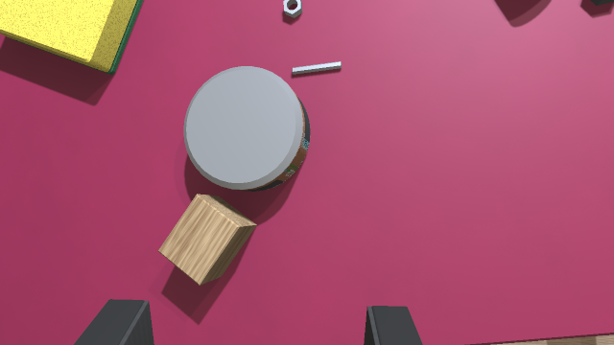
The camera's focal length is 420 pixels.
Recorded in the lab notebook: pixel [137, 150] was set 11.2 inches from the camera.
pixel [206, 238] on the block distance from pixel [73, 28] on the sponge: 6.5 inches
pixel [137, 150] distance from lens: 11.2 inches
